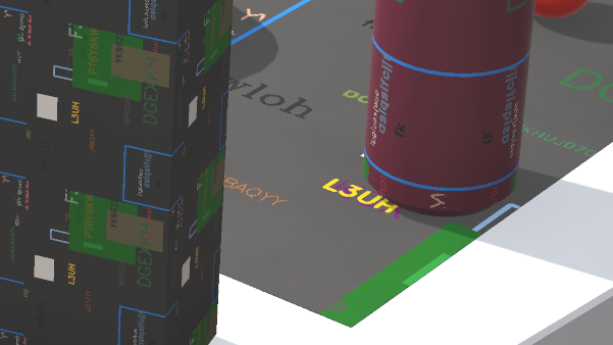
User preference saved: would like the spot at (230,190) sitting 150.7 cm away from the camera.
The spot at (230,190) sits 125.6 cm from the camera.
